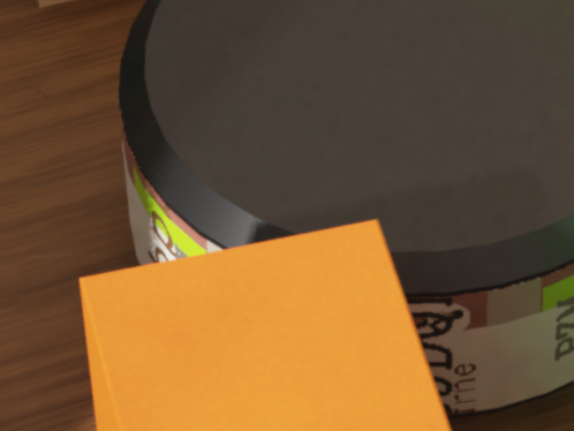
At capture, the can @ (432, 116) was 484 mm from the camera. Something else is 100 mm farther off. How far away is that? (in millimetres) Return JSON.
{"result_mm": 584}
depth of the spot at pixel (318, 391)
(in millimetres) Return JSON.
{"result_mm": 418}
